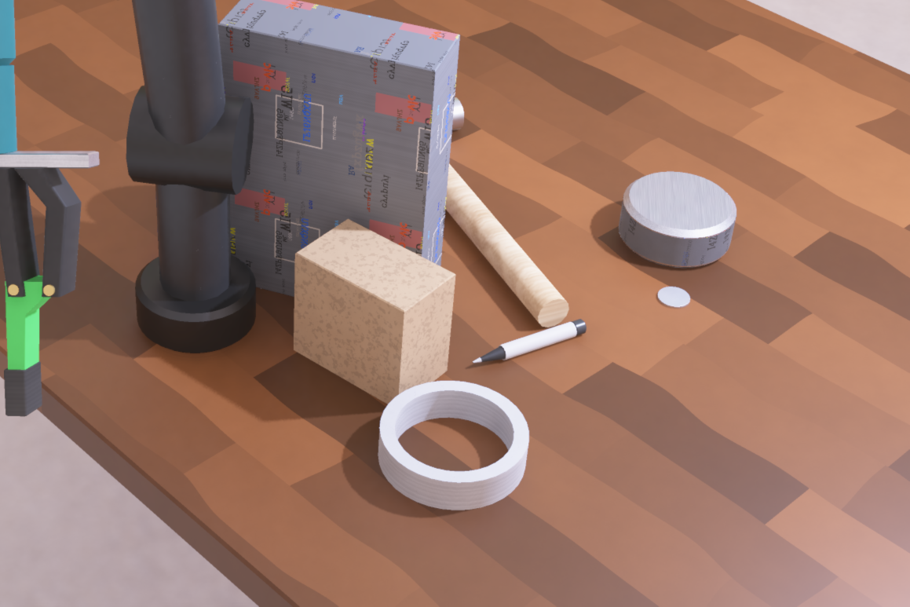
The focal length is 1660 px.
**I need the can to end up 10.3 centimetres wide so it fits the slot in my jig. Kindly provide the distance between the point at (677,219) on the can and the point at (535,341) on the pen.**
Estimated: 16.3 centimetres.

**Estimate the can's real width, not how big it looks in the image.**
Probably around 8.3 centimetres.

